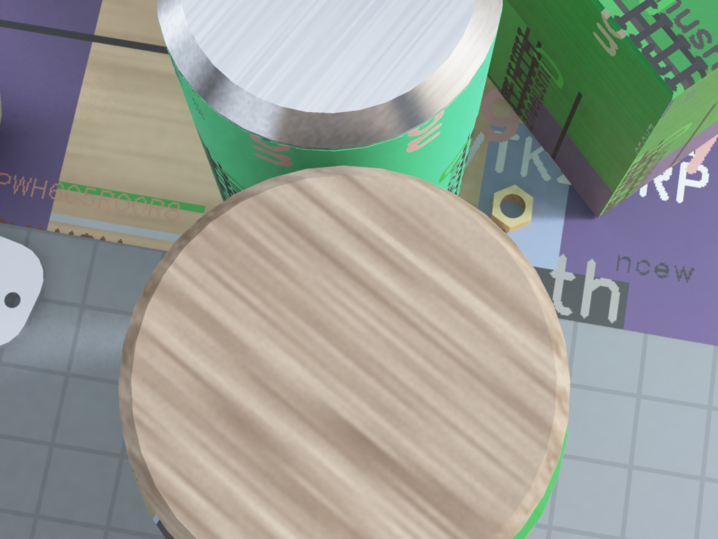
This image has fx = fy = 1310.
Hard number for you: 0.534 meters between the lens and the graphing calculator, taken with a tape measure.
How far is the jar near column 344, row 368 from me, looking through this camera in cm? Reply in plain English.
The jar near column 344, row 368 has a depth from the camera of 16.6 centimetres.

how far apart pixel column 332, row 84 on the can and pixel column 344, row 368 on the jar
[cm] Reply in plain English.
Taking depth into account, pixel column 332, row 84 on the can and pixel column 344, row 368 on the jar are 4.7 centimetres apart.

